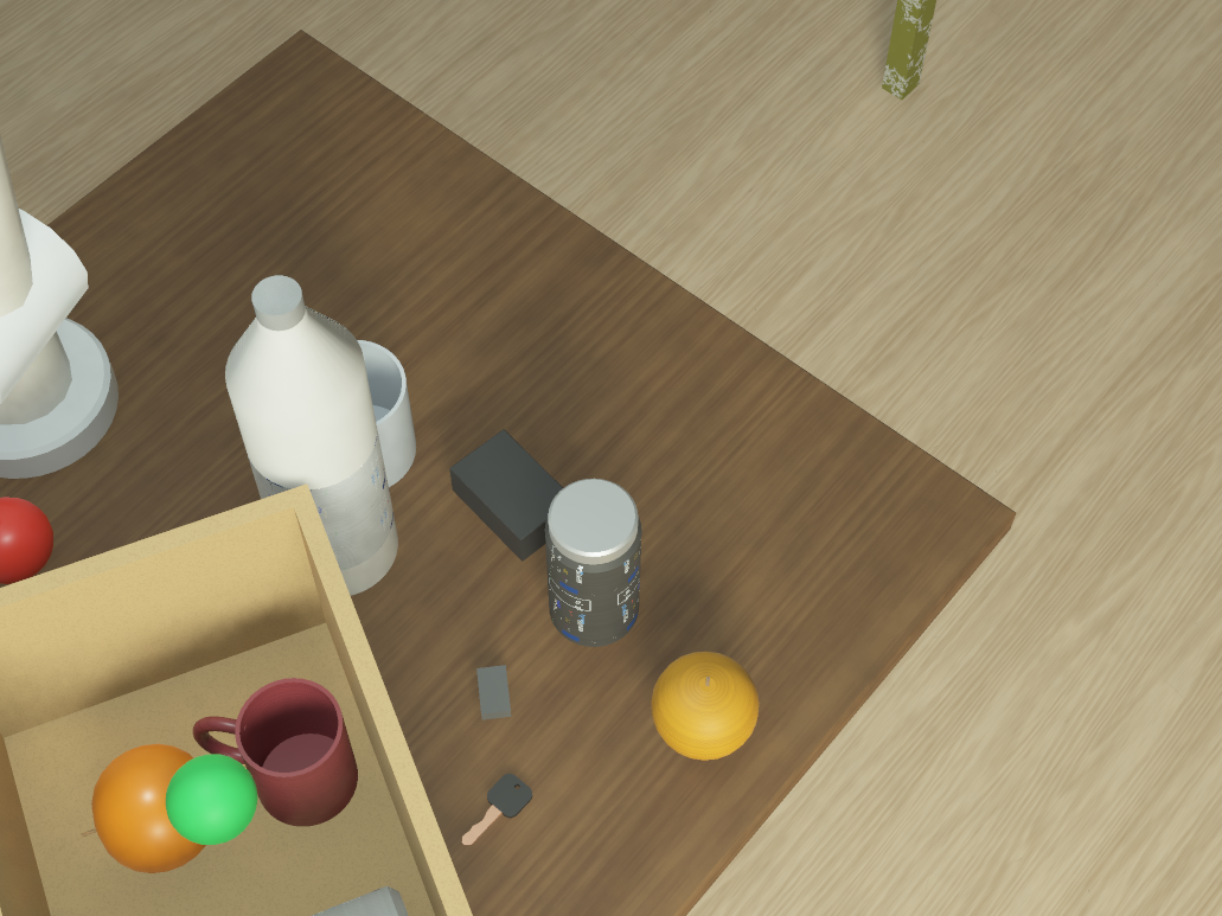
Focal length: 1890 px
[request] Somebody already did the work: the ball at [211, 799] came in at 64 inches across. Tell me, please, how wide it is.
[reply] About 2.2 inches, going by the photo. Is 64 inches a typo?
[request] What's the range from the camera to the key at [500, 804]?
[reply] 51 inches
